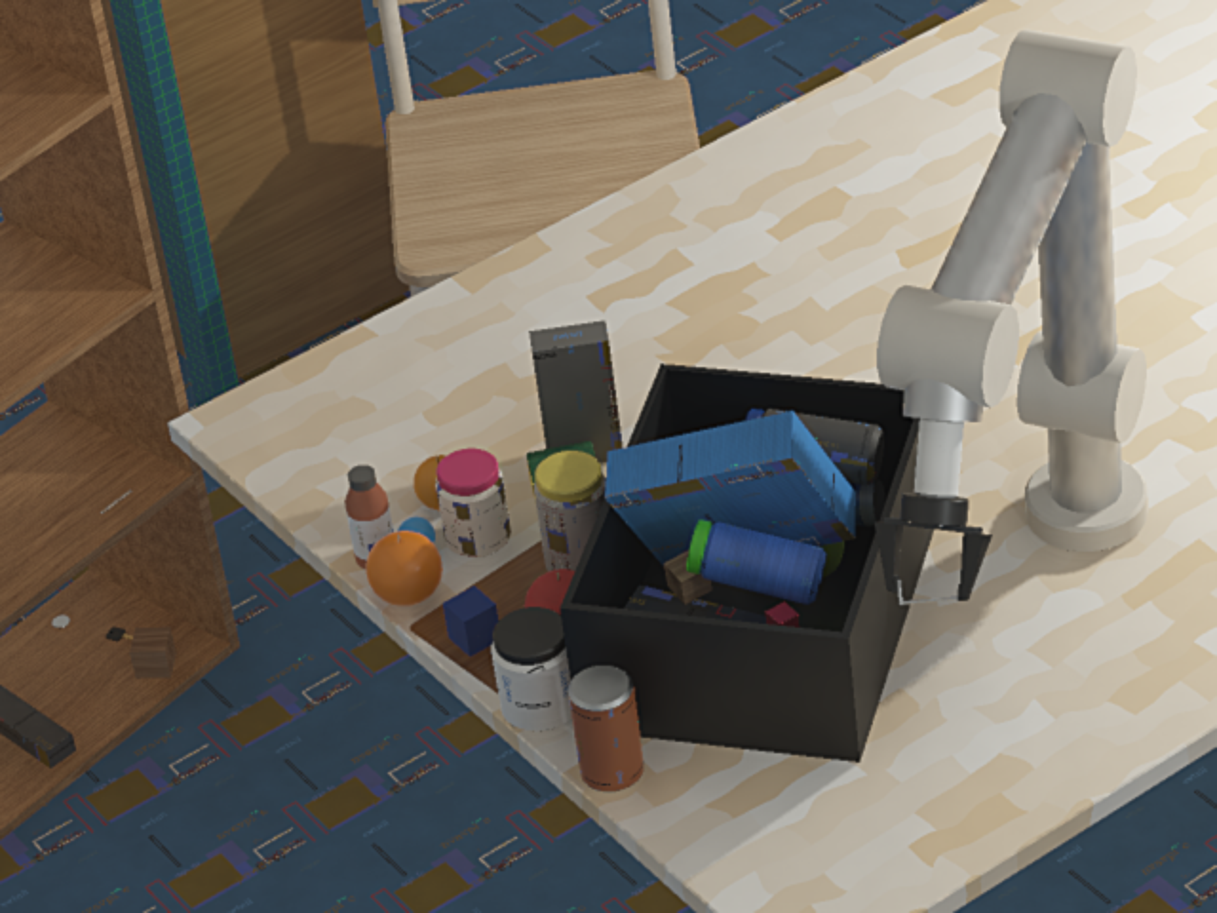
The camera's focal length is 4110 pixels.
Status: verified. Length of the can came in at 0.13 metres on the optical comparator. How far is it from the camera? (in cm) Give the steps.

Real span ≈ 13.0 cm (from the question)
Opposite edges: (597, 666), (615, 790)
Span in the image = √((615 - 597)² + (790 - 666)²) = 125 px
Depth = focal length · real span / span in the image = 4110 · 13.0 / 125 = 427.4 cm
